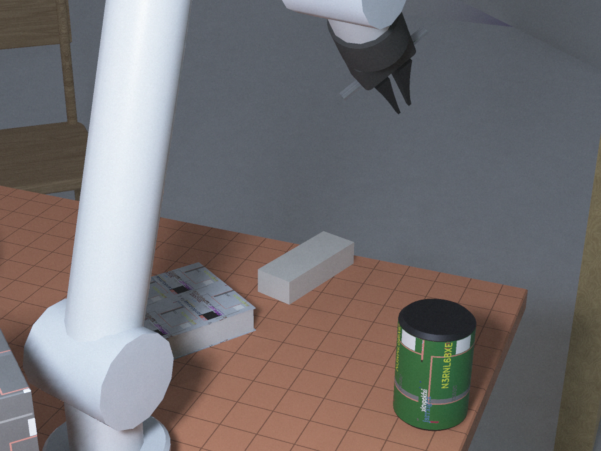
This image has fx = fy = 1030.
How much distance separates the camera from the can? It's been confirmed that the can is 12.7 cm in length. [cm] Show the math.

True span ≈ 12.7 cm (as stated)
Edge pixels: (428, 430), (438, 299)
Span in the image = sqrt((438 - 428)^2 + (430 - 299)^2) = 131 px
Distance from the camera = focal length * true span / span in the image = 1030 * 12.7 / 131 = 99.9 cm
